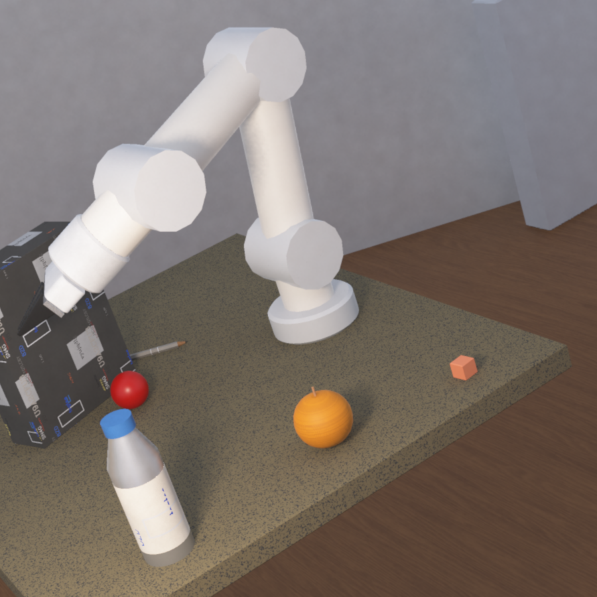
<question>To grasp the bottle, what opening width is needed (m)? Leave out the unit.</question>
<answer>0.049</answer>
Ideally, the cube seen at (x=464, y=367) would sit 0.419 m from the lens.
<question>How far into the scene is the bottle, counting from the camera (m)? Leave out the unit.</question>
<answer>1.2</answer>
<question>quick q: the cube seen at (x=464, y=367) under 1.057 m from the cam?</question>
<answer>no</answer>
